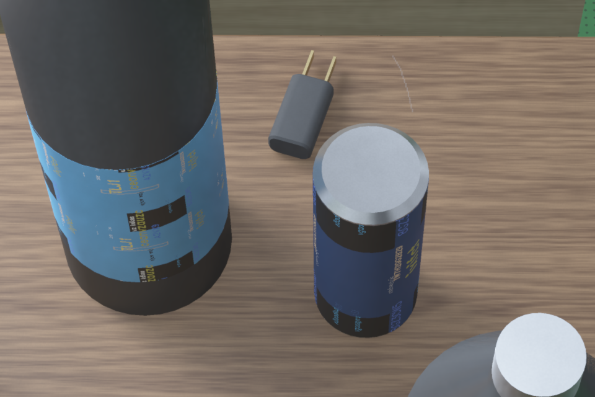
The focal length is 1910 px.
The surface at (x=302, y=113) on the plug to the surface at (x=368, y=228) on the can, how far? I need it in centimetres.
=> roughly 16.9 cm
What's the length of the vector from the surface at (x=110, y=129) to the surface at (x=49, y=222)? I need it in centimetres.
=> roughly 20.5 cm
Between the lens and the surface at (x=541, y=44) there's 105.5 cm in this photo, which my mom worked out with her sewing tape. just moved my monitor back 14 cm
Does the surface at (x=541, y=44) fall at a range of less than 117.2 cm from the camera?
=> yep
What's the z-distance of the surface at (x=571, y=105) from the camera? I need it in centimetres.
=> roughly 103.6 cm
